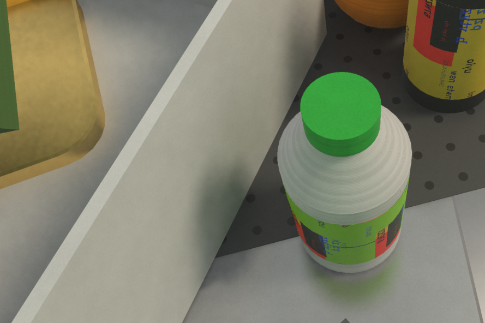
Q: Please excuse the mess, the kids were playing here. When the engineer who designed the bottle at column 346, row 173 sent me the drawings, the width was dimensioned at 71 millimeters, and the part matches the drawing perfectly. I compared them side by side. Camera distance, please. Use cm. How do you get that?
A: Real size = 7.1 cm (as stated)
Endpoints: (278, 162), (408, 182)
Size in pixels = sqrt((408 - 278)^2 + (182 - 162)^2) = 132 px
Focal length: about 550 px
Depth = focal length * real size / size in pixels = 550 * 7.1 / 132 = 29.6 cm
